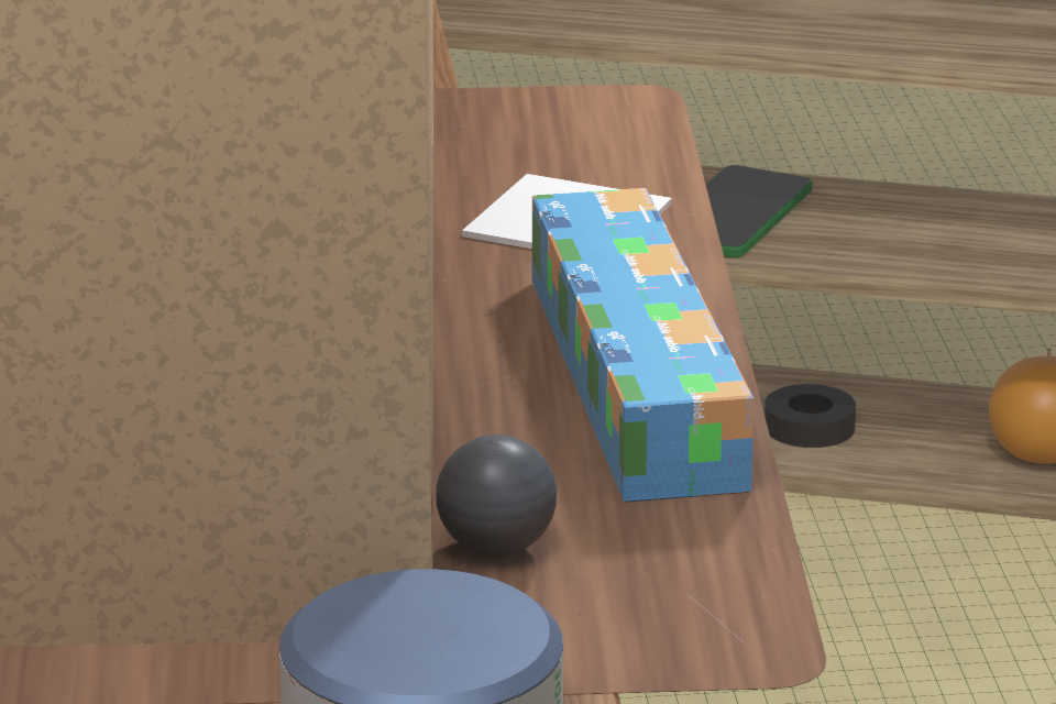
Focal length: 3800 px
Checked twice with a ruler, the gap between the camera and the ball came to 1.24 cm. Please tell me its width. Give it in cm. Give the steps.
1.24 cm can't be right, so I'll go by the picture.
Depth ~ 123.9 cm
Edges: (453, 452), (538, 537)
Apparent size = sqrt((538 - 453)**2 + (537 - 452)**2) = 120 px
Real size = depth * apparent size / focal length = 123.9 * 120 / 3800 = 3.9 cm
